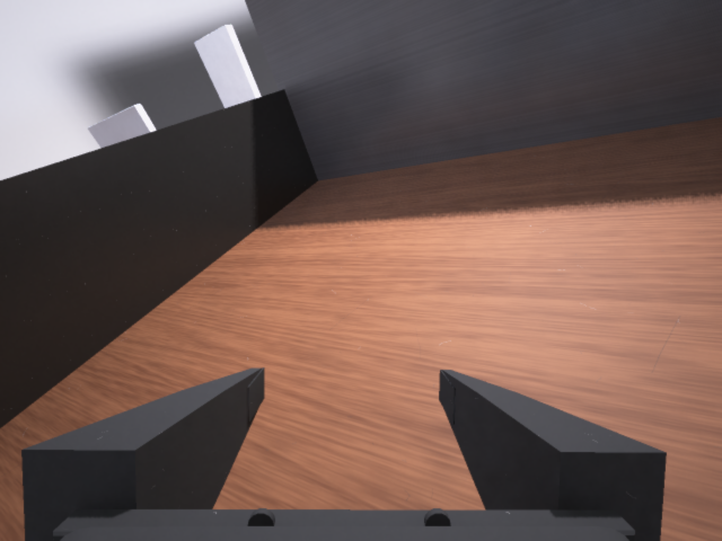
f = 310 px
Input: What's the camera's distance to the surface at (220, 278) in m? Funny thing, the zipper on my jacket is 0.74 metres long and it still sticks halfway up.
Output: 0.583
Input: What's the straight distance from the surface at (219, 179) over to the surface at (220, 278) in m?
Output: 0.232
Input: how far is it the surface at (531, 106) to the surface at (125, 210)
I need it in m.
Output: 0.788
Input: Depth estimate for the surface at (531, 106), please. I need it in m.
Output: 0.64
